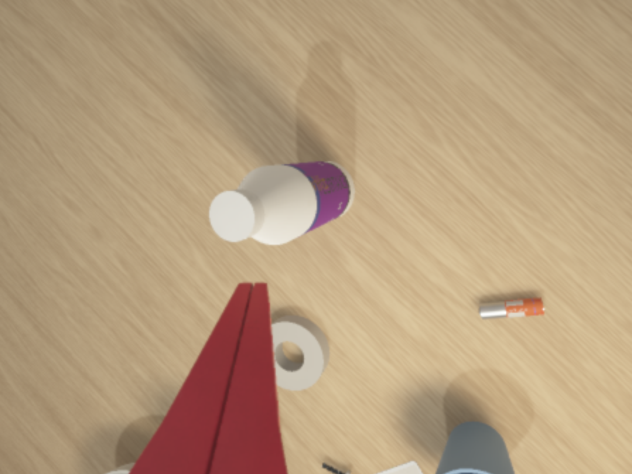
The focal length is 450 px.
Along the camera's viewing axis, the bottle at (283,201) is 28.9 cm out.
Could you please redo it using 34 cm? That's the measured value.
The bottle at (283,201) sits 34 cm from the camera.
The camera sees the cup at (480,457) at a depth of 41.8 cm.
